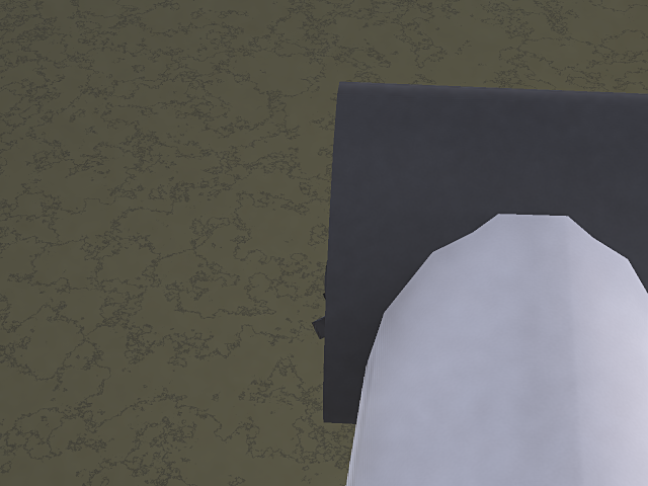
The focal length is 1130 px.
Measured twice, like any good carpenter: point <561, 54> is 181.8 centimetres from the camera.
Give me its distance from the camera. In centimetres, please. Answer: 181.8 centimetres
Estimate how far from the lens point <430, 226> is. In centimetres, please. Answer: ~23.8 centimetres
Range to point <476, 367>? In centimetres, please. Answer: ~20.1 centimetres
